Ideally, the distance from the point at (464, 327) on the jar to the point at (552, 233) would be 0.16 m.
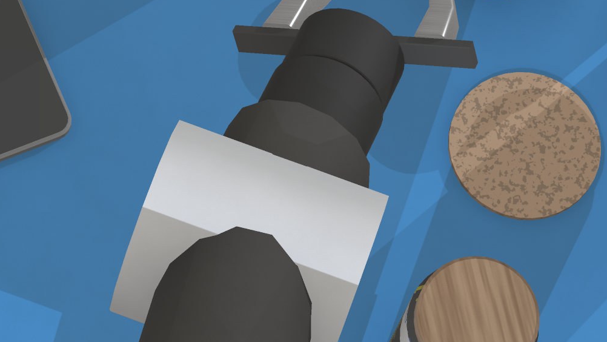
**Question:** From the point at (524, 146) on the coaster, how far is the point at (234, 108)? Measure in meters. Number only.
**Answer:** 0.17

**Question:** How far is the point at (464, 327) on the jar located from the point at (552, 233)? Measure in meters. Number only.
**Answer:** 0.19

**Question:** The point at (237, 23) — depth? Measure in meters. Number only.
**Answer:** 1.71

